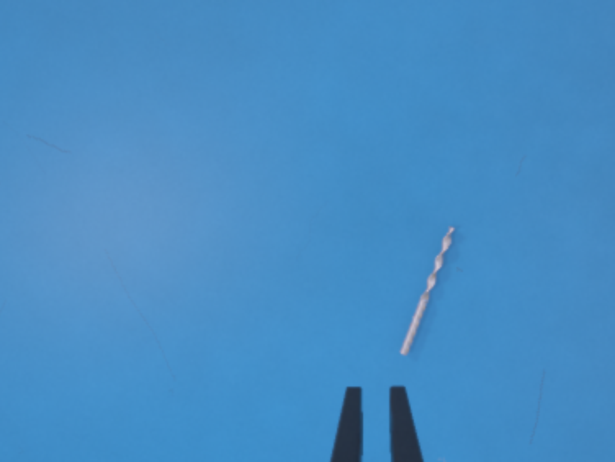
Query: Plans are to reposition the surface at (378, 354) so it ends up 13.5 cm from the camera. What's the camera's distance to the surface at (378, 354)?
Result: 22.8 cm
